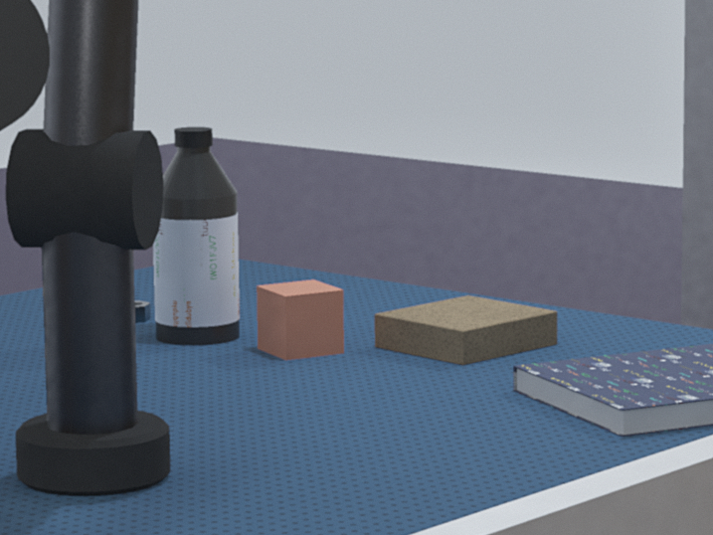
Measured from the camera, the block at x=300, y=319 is 2 meters away.
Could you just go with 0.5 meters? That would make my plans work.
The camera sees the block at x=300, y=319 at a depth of 2 meters.
